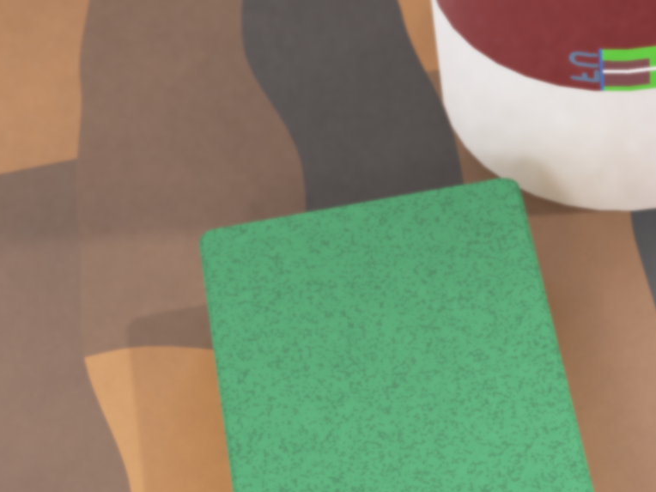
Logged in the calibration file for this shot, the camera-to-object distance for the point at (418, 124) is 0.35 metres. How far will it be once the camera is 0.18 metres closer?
That would be 0.17 metres.
